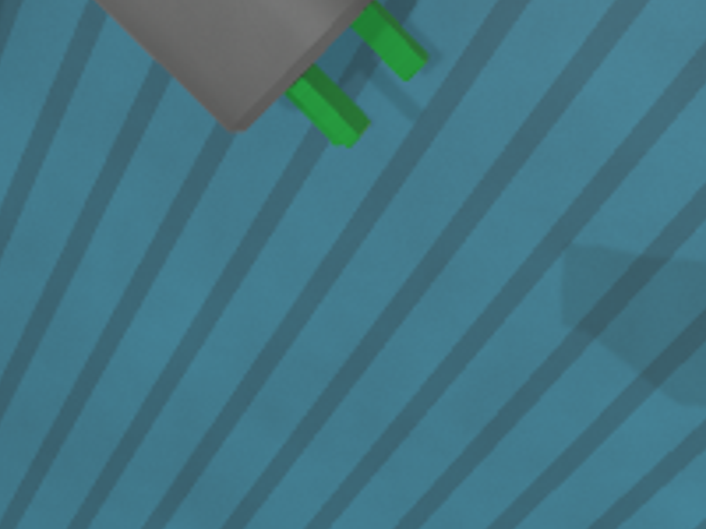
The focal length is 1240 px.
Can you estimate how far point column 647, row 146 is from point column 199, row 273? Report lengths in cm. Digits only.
11.4
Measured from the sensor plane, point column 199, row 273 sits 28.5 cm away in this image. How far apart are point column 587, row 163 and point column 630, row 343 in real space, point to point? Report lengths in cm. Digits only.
4.2
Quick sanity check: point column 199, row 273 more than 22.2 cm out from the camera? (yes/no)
yes
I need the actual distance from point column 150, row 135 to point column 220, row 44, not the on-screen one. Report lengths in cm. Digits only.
5.4
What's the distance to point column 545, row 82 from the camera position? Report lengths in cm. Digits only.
24
